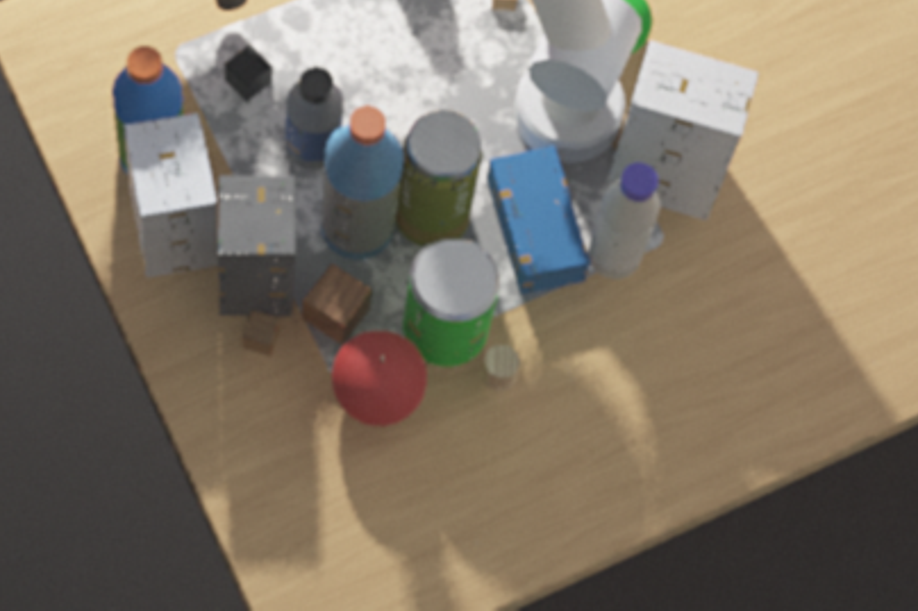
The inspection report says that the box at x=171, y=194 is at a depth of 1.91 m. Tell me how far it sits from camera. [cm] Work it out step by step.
Distance: about 191.0 cm (as stated)
Answer: 191.0 cm
